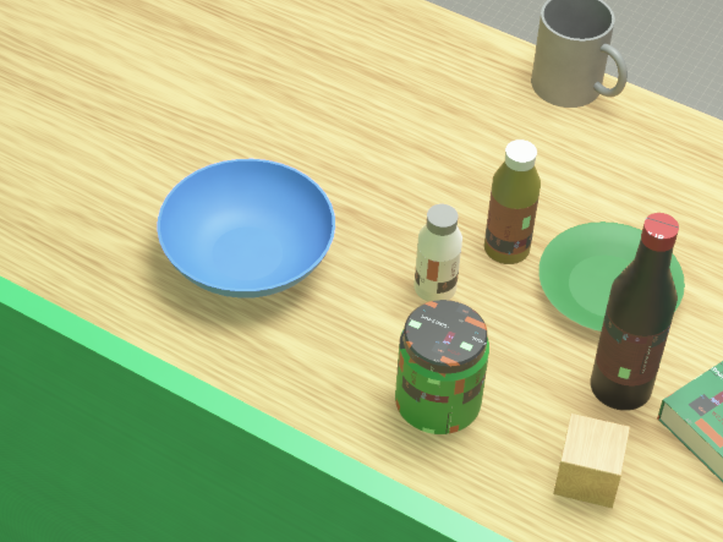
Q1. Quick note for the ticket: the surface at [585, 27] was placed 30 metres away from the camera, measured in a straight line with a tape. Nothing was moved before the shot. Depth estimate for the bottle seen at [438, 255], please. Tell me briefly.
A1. Somewhere near 1.58 metres.

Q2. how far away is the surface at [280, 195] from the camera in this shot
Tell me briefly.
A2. It's roughly 1.69 metres from the lens.

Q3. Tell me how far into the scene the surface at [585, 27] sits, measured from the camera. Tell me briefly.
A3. 30 metres can't be right. It looks like about 1.83 metres.

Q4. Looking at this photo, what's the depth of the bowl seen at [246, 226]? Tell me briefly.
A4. 1.69 metres, roughly.

